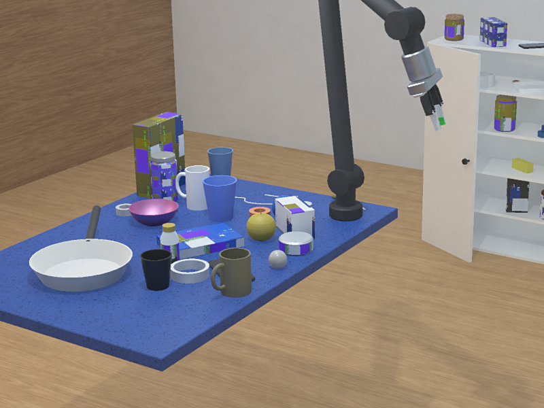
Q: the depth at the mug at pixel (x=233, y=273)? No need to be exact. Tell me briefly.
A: Approximately 2.4 metres.
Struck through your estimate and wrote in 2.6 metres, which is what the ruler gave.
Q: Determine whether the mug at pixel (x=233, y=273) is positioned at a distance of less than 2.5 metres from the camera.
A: no
